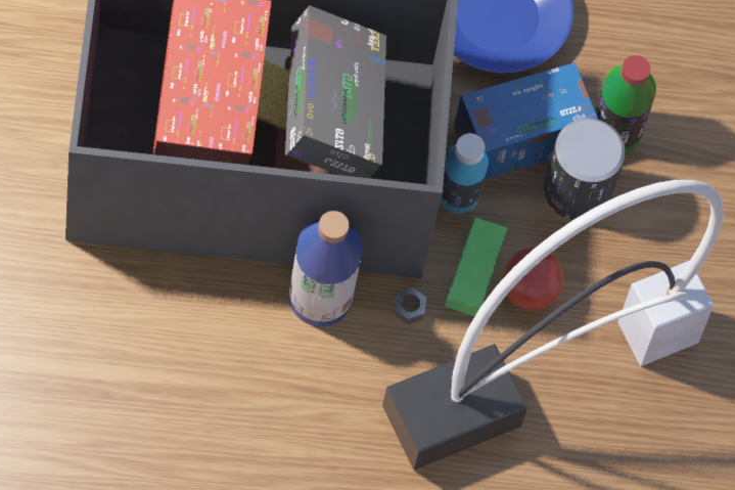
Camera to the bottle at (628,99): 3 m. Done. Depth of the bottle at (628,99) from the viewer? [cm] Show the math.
Depth ≈ 300.0 cm (as stated)
No estimate is needed, so the answer is 300.0 cm.
